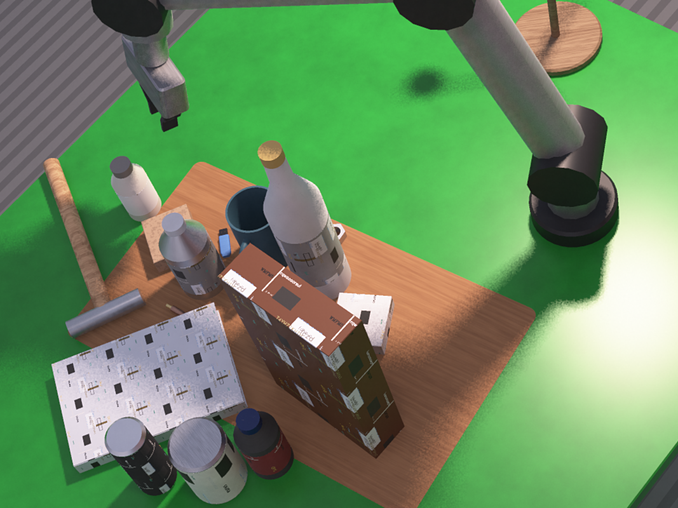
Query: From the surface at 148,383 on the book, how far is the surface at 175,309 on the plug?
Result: Just about 0.12 m.
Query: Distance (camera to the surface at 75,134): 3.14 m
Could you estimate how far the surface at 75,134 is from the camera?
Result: It's 3.14 m, as stated.
